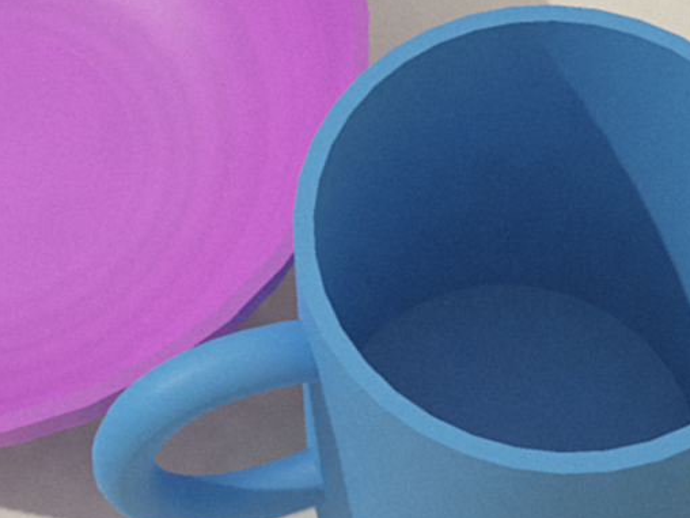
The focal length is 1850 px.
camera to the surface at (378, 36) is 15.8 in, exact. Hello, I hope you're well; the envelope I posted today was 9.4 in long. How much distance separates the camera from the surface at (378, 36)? 15.8 in.
